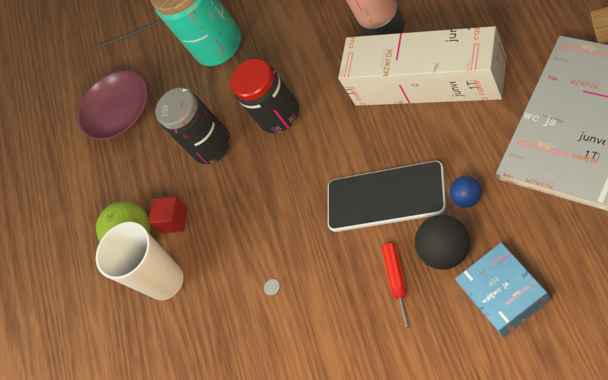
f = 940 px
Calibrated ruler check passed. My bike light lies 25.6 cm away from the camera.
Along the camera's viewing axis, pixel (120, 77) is 149.3 cm out.
